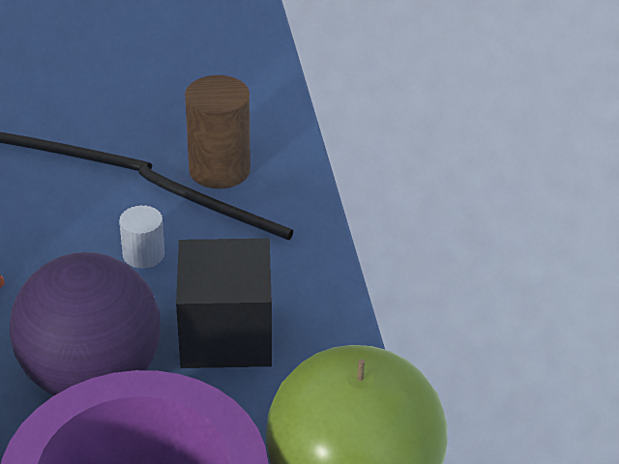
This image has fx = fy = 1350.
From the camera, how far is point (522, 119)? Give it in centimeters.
approximately 227.5 cm
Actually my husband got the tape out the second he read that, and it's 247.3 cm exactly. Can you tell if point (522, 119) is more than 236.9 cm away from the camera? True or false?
true
